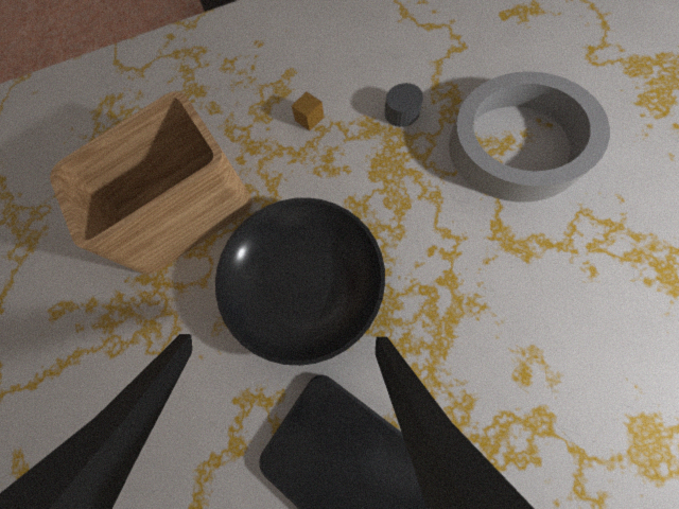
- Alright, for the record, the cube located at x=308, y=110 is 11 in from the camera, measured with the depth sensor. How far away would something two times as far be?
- 22 in
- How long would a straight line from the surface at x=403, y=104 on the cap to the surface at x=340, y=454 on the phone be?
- 10.3 in
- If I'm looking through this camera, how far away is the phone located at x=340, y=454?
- 8.2 in
